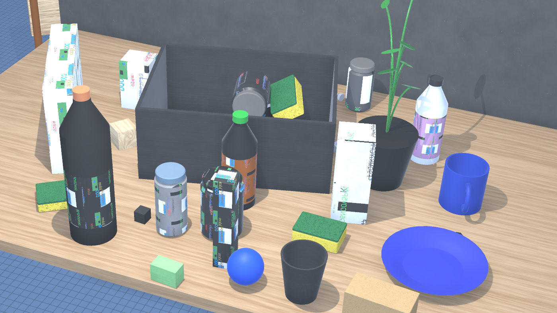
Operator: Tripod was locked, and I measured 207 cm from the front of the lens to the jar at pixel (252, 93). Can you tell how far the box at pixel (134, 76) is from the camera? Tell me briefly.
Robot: 225 cm.
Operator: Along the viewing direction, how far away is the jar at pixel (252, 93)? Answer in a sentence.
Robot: The answer is 207 cm.
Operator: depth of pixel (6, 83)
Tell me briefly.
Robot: 240 cm from the camera.
